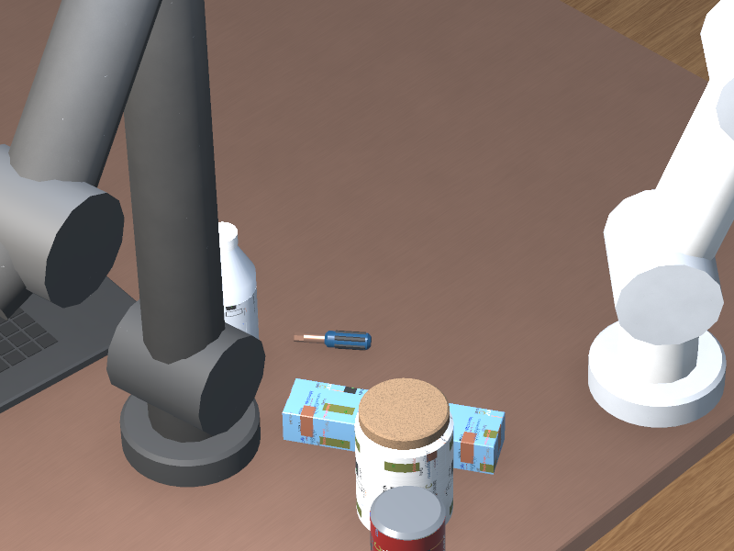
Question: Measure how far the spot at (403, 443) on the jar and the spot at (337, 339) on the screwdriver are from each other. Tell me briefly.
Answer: Around 0.29 meters, point to point.

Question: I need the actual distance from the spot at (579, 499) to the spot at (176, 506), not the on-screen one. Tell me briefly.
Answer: It comes to 0.37 meters.

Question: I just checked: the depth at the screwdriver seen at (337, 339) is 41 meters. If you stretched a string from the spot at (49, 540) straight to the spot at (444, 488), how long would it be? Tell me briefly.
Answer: Somewhere around 0.37 meters.

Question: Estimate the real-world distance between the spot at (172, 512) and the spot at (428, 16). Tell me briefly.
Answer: Approximately 0.8 meters.

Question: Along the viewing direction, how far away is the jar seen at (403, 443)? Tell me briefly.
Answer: It's 2.95 meters away.

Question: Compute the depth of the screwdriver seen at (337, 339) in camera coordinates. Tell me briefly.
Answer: I think there's been a mix-up: it looks like 3.22 meters, not 41 meters.

